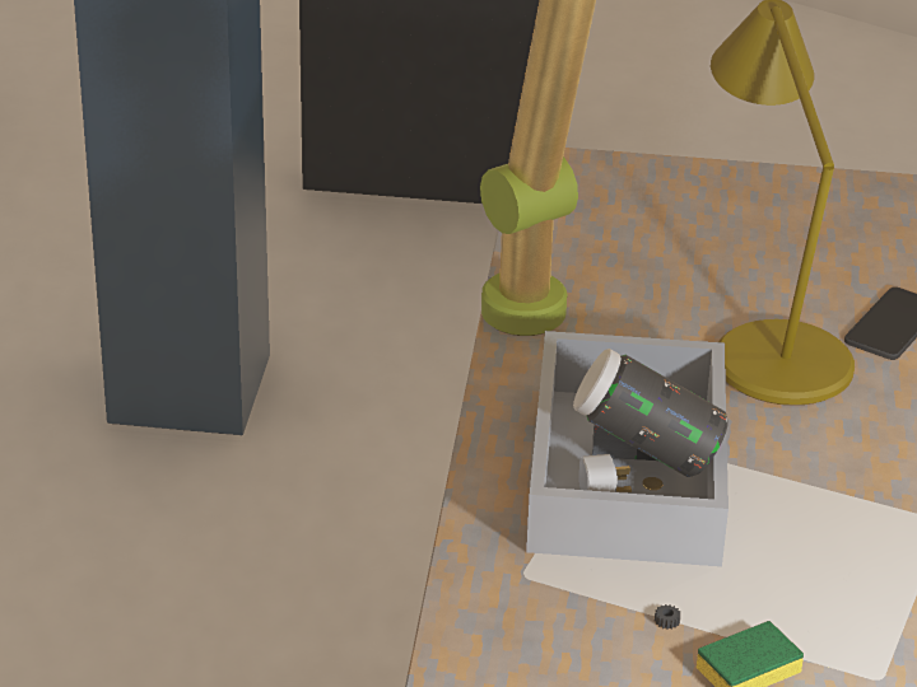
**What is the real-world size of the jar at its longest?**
0.15 m.

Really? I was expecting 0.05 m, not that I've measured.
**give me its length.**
0.15 m.

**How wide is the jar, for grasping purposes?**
0.08 m.

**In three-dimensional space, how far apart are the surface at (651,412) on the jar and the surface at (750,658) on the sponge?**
0.28 m.

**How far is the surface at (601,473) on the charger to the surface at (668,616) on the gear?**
0.19 m.

